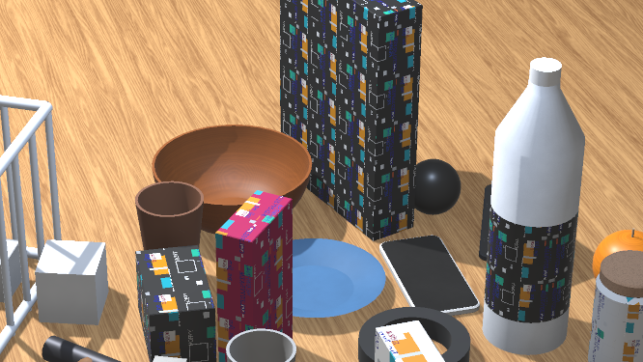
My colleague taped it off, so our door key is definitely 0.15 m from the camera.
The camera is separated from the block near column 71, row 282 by 1.96 m.
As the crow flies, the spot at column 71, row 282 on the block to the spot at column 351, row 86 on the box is 0.38 m.
